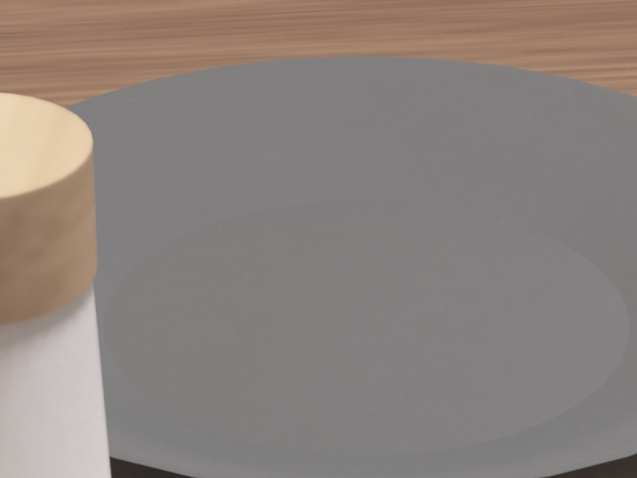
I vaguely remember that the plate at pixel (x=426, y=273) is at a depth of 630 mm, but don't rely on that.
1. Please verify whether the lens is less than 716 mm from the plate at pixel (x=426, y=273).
no
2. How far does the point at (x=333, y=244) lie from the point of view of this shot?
896 mm
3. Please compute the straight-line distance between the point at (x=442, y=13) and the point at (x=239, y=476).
301 mm
